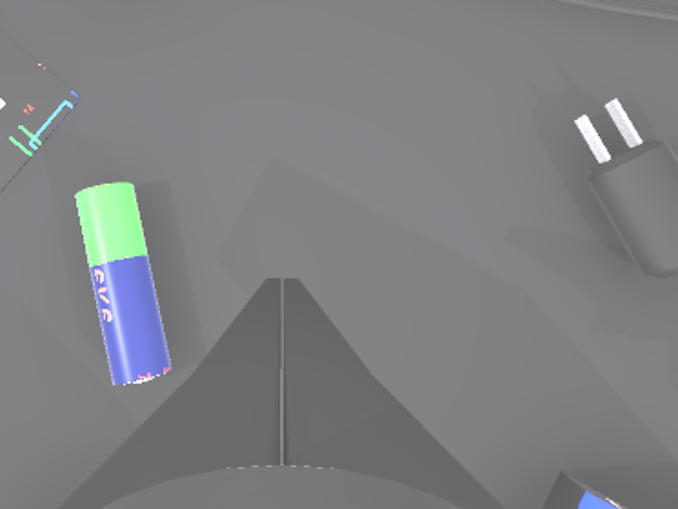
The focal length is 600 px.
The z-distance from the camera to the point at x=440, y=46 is 23.6 cm.
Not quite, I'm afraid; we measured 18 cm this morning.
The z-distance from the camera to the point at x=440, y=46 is 18 cm.
